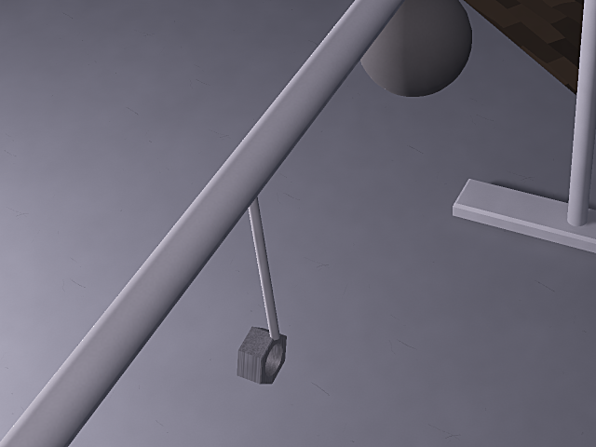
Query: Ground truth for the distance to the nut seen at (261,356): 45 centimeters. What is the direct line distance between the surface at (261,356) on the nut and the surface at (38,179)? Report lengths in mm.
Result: It comes to 665 millimeters.
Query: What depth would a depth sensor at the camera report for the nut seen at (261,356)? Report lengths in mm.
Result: 450 millimeters, as you mentioned.
